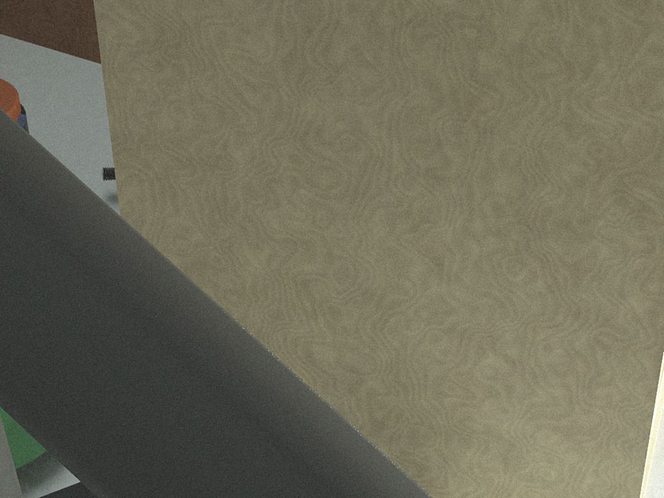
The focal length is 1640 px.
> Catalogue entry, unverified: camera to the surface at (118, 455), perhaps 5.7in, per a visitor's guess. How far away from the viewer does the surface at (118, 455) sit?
20.5in
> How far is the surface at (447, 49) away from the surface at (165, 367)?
13.1in
